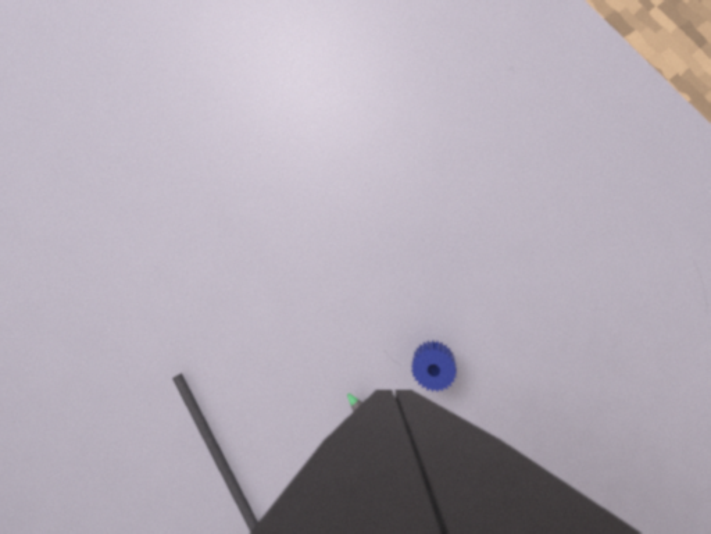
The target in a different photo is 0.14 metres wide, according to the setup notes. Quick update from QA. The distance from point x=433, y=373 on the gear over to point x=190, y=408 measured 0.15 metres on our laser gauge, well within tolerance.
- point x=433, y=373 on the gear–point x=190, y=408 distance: 0.15 metres
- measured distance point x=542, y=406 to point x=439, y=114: 0.15 metres
